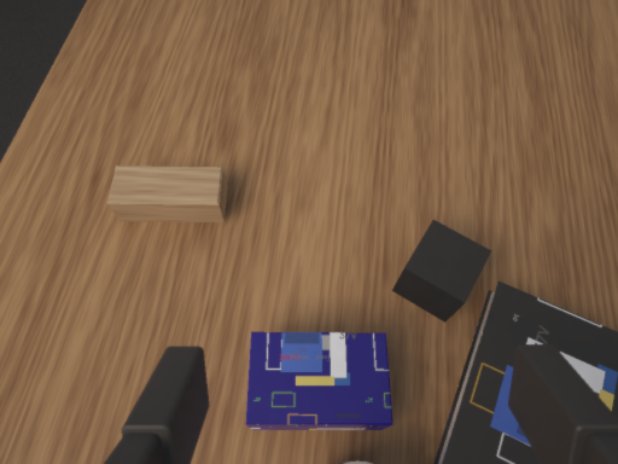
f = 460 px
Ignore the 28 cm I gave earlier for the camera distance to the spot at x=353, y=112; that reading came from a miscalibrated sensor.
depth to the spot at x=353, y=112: 35 cm
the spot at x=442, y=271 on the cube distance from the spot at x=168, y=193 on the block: 17 cm
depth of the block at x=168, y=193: 29 cm
